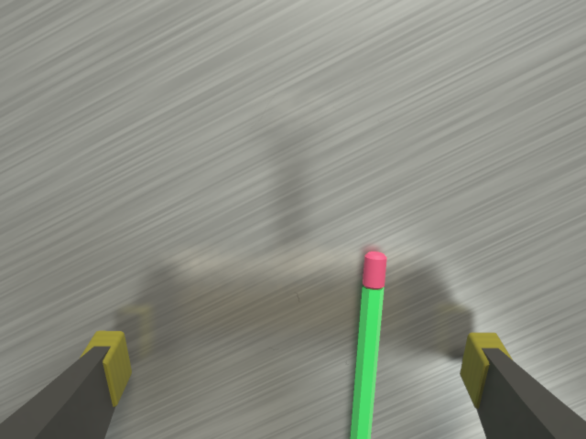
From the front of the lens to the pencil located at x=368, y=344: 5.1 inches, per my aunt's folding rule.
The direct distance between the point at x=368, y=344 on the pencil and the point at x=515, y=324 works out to 1.8 inches.
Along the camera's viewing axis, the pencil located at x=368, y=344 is 5.1 inches out.
